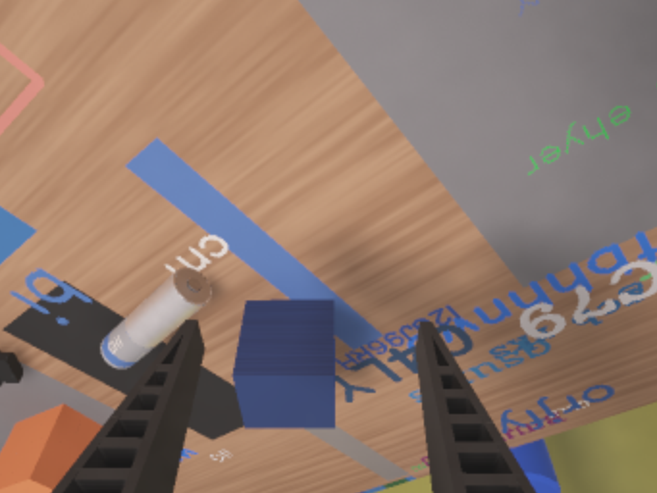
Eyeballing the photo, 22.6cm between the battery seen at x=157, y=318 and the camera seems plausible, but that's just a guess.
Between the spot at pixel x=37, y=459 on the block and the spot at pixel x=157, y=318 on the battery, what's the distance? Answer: 14.2cm
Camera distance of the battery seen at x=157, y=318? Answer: 23.4cm
